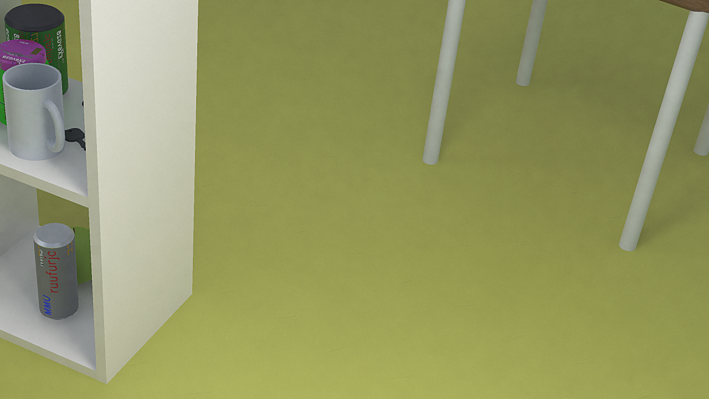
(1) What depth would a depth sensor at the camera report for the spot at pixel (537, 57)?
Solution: 7.7 feet
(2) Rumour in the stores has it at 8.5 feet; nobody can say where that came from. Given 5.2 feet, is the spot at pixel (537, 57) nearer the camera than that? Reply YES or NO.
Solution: NO
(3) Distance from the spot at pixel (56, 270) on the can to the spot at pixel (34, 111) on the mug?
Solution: 0.9 feet
